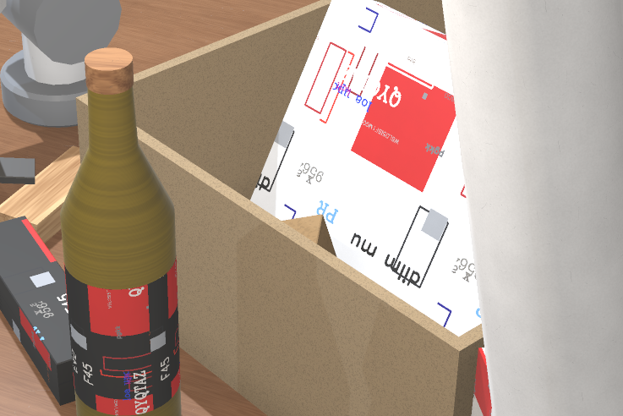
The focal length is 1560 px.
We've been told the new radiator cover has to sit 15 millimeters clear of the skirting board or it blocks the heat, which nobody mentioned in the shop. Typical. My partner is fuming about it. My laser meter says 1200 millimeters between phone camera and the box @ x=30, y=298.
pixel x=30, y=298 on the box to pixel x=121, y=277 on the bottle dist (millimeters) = 200
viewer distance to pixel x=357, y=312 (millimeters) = 1019
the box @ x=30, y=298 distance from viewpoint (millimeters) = 1200
